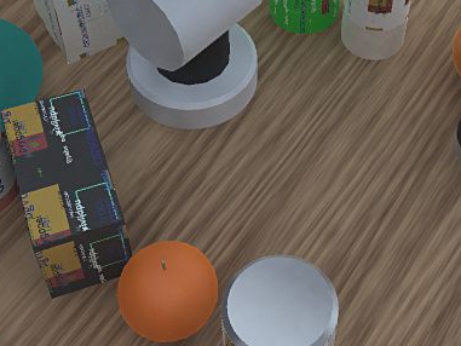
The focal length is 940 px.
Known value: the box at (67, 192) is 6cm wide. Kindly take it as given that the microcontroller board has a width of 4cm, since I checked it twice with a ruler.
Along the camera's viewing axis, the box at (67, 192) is 65cm out.
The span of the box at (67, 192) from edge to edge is 6cm.
